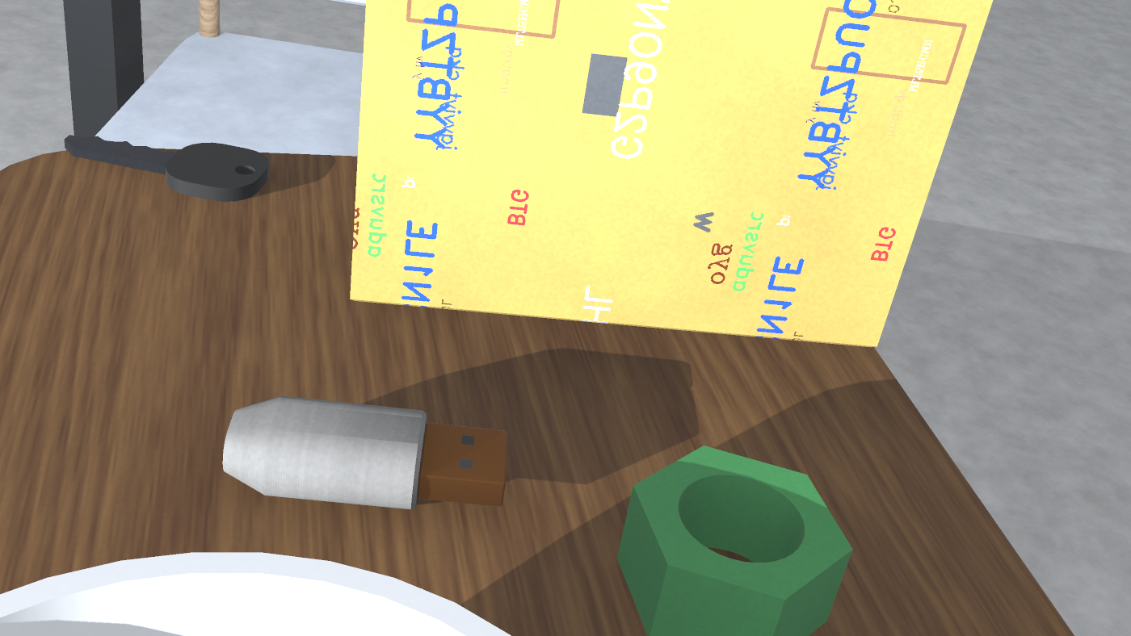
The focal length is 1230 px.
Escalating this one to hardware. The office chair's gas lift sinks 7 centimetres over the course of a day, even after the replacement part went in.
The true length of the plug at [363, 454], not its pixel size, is 4 centimetres.
